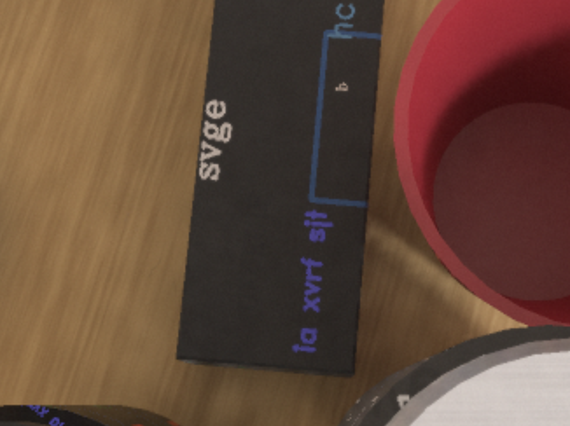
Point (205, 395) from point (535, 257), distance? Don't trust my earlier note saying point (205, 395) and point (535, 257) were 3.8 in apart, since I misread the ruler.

about 3.9 in

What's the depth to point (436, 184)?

about 13.1 in

